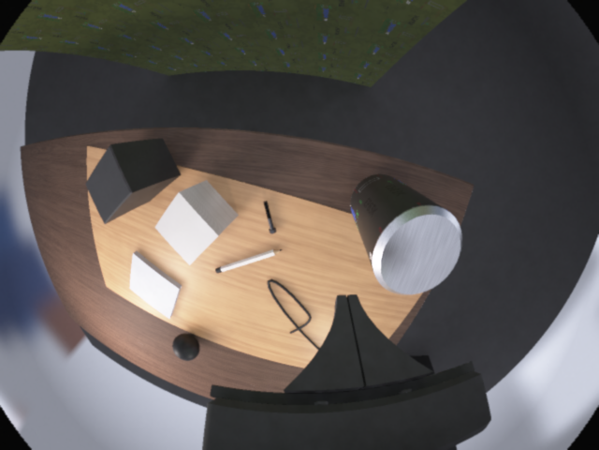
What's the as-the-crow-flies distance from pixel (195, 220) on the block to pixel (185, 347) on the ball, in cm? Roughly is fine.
28
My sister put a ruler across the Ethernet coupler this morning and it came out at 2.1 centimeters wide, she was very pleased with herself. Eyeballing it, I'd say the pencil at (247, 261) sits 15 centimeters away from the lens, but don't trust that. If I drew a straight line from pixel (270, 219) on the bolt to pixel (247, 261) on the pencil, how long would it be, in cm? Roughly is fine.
7
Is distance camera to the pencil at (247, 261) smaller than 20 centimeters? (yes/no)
No.
